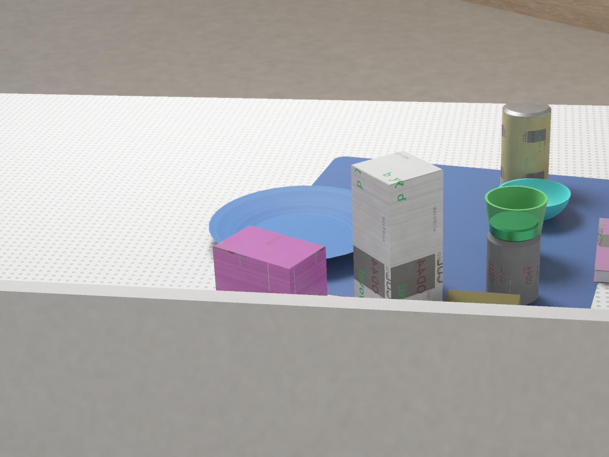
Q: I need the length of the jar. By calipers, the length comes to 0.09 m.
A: 0.09 m
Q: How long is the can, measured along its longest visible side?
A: Approx. 0.1 m
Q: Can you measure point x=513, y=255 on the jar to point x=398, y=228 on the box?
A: Approx. 0.15 m
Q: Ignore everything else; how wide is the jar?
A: Approx. 0.06 m
